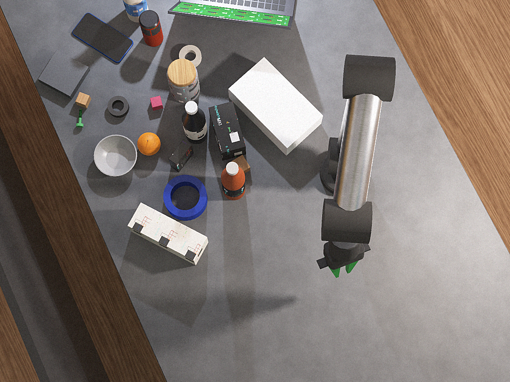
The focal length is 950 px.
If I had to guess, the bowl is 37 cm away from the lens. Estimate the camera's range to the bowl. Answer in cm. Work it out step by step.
Physical size ≈ 11.3 cm
Edge pixels: (100, 170), (130, 140)
Size in the image = √((130 - 100)² + (170 - 140)²) = 42 px
Distance from the camera = focal length × physical size / size in the image = 950 × 11.3 / 42 = 255.6 cm
